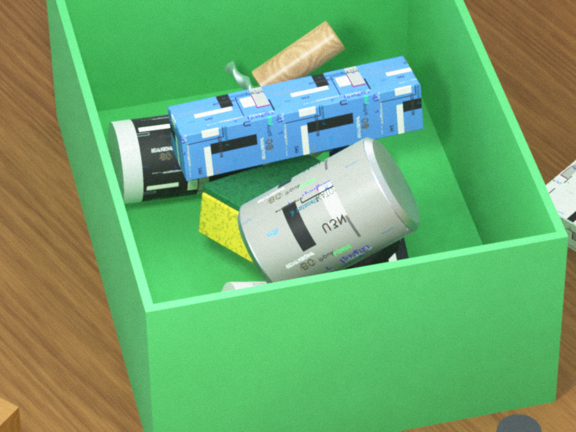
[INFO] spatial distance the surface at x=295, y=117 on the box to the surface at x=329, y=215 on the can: 0.18 metres.
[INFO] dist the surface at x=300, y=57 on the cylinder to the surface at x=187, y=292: 0.2 metres.
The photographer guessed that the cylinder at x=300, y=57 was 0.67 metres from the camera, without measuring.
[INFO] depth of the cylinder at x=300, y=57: 2.25 metres.
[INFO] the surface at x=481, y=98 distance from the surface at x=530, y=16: 0.3 metres.
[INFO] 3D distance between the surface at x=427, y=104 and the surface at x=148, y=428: 0.43 metres.
